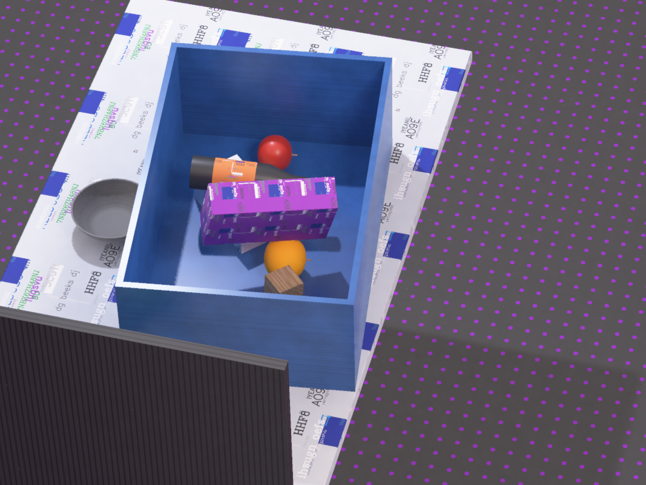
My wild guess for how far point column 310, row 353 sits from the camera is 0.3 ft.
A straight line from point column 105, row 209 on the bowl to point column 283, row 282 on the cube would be 1.5 ft long.
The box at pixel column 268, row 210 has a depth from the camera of 16.4 ft.
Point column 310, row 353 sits 16.3 ft from the camera.
